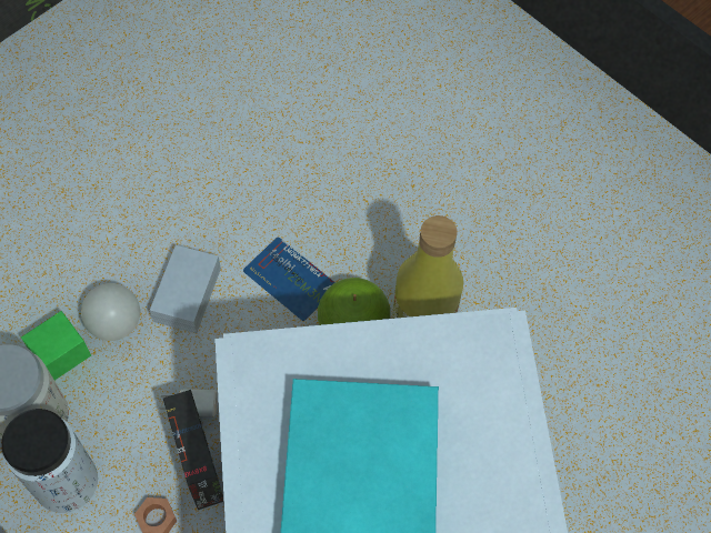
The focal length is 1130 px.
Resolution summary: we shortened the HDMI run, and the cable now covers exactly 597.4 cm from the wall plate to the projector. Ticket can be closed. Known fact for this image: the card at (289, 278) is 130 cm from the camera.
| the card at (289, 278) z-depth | 130 cm |
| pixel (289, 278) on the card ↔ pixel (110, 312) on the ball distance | 20.9 cm |
